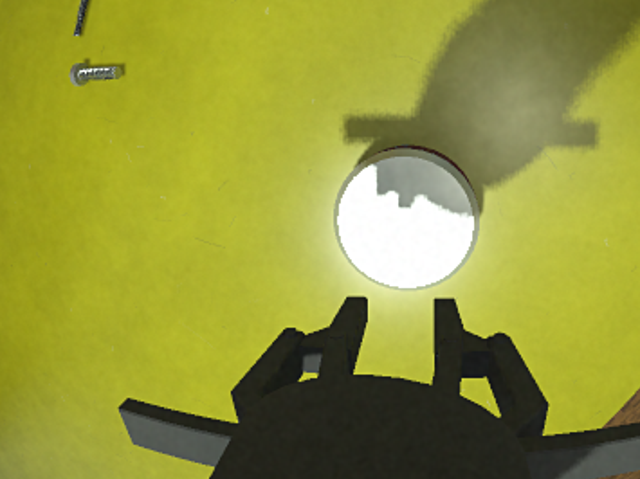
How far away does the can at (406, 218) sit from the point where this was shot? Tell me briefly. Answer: I'd estimate 24 cm.
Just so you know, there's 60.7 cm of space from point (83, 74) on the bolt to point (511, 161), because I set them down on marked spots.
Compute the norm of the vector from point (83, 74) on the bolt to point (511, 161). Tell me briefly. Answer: According to the information above, 60.7 cm.
